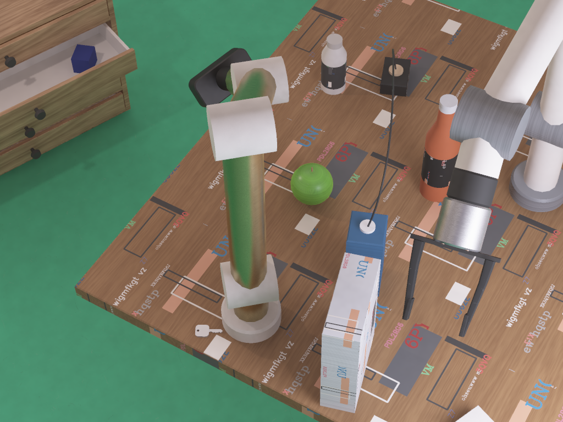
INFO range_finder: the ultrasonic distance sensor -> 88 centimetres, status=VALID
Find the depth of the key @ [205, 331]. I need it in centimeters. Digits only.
189
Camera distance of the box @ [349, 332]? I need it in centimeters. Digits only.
164
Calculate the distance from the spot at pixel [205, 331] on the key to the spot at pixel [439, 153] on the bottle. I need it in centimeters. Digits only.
50
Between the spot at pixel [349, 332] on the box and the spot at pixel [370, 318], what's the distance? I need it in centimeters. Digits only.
10
